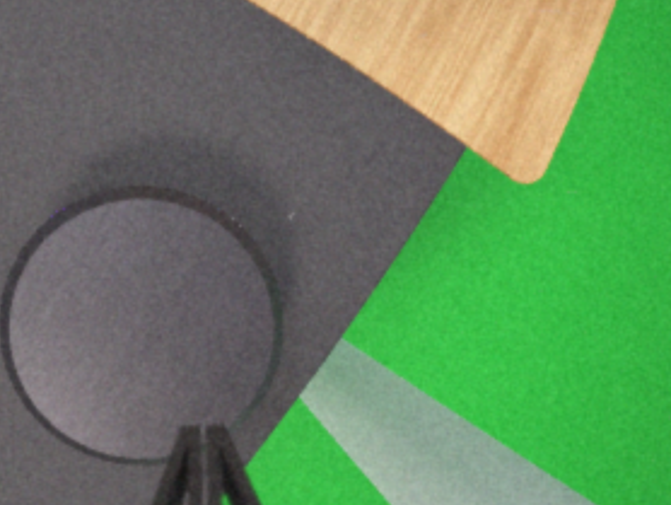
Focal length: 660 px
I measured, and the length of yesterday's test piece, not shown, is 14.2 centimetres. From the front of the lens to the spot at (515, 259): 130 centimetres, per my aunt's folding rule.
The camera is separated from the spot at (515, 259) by 130 centimetres.
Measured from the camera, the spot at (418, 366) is 125.4 centimetres away.
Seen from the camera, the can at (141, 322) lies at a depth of 18.2 centimetres.
